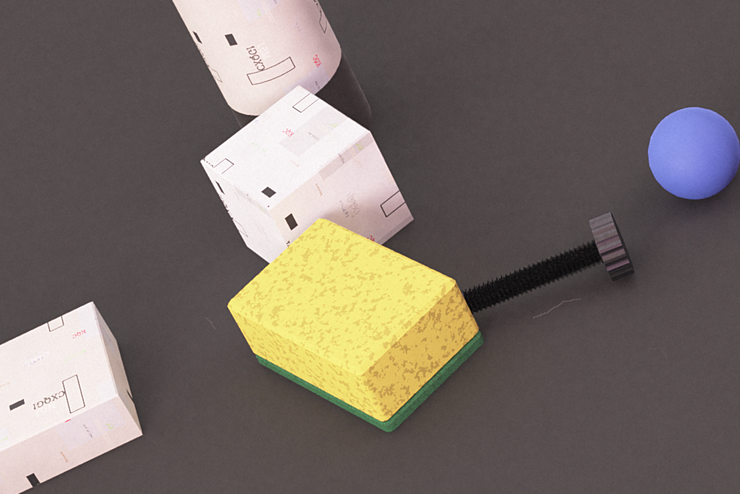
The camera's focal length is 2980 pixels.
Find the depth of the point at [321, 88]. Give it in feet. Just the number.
4.6

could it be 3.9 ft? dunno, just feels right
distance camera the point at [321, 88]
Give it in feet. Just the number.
4.6

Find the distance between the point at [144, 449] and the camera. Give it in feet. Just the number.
4.3

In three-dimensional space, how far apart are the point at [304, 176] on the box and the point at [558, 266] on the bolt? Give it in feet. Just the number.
0.4

